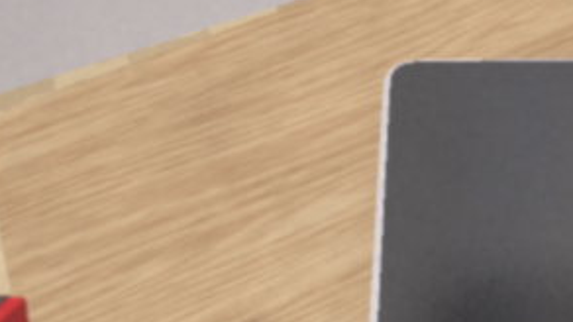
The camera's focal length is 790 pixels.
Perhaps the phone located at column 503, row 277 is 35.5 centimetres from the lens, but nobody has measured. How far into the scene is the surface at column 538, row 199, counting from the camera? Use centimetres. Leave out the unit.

22.7

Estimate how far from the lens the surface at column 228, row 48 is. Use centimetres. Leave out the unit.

29.6

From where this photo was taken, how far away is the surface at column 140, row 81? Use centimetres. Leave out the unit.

29.2

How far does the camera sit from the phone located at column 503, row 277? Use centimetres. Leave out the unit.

21.5

